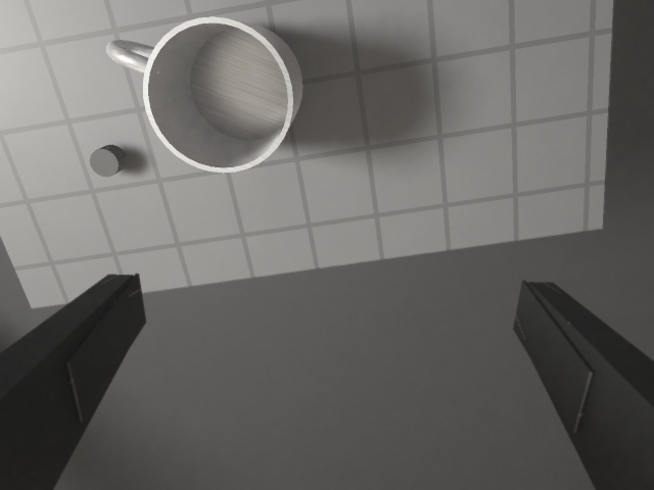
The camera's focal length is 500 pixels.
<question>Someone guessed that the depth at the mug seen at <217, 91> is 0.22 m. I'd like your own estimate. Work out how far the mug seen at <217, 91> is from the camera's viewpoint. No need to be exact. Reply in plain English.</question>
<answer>The range from the camera to the mug seen at <217, 91> is 0.38 m.</answer>
